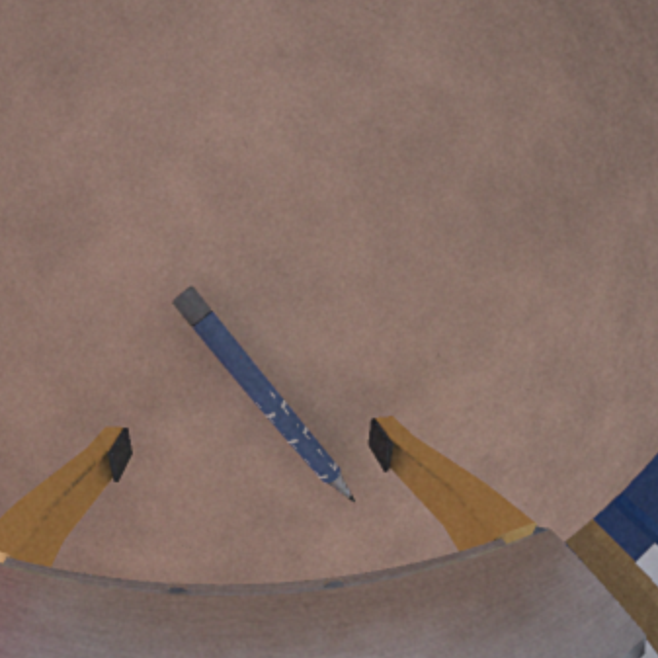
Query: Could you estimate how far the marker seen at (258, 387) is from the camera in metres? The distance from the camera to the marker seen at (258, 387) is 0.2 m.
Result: Depth: 0.2 m.
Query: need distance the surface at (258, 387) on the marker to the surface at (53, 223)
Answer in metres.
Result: Straight line: 0.158 m.
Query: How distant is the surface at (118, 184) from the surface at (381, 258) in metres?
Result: 0.159 m
